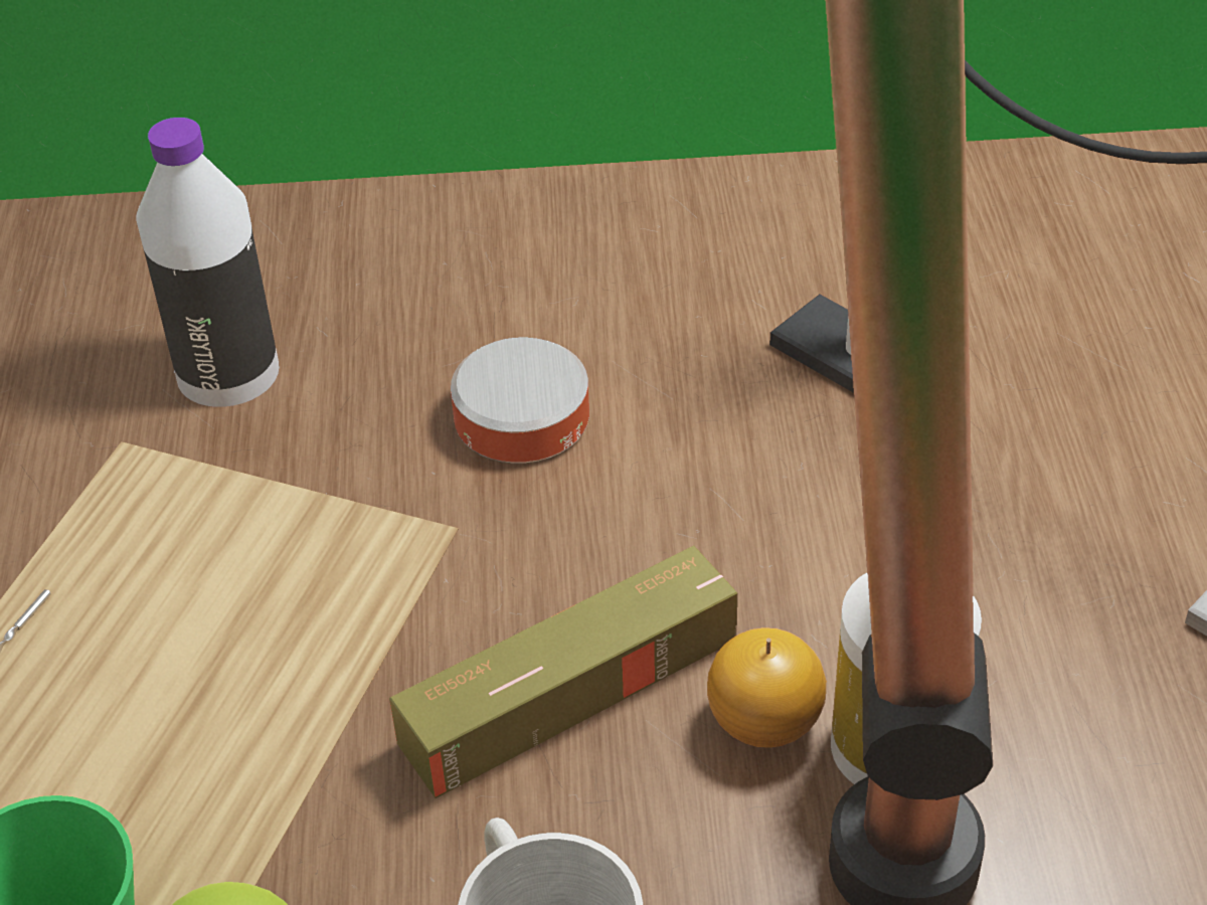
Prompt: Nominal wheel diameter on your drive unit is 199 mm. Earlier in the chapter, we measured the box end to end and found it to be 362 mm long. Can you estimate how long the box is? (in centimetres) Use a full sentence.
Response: The longest visible dimension of the box is 36.2cm.

